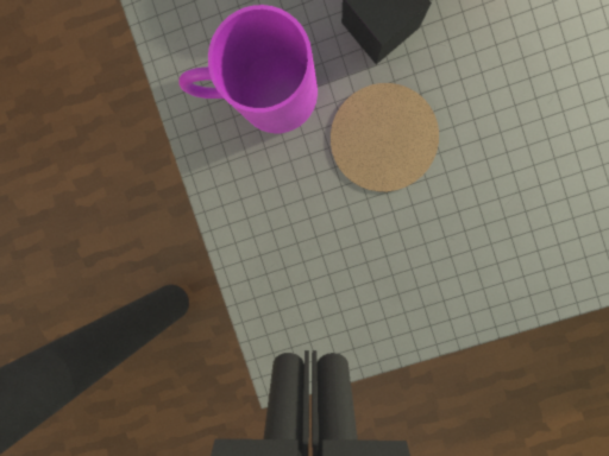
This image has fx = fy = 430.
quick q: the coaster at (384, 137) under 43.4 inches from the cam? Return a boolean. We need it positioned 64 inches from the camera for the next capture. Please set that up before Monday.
True
